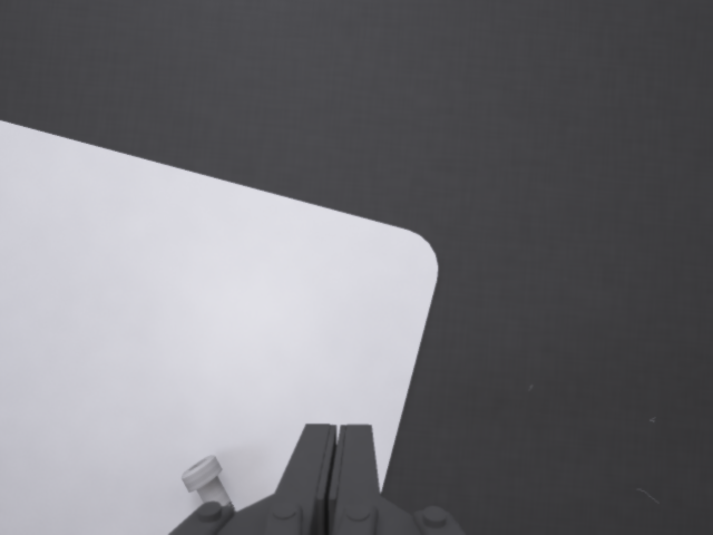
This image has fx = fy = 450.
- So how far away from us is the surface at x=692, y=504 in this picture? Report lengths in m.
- 0.16m
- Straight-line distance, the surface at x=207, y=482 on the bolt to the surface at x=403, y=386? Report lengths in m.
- 0.073m
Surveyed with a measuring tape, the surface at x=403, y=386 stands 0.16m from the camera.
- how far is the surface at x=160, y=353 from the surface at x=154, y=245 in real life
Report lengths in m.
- 0.039m
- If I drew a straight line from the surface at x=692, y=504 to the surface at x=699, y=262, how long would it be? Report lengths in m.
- 0.086m
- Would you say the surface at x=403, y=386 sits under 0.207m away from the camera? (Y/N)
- Y
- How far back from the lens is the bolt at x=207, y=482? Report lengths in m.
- 0.147m
